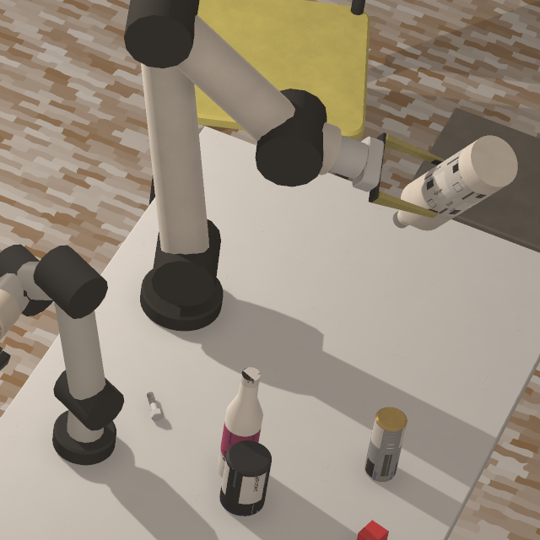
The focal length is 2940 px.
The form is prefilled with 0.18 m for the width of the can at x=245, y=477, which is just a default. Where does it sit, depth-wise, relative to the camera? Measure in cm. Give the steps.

Physical span ≈ 7.3 cm
Opposite edges: (223, 474), (267, 482)
Span in pixels = √((267 - 223)² + (482 - 474)²) = 45 px
Depth = focal length × physical span / span in pixels = 2940 × 7.3 / 45 = 476.9 cm
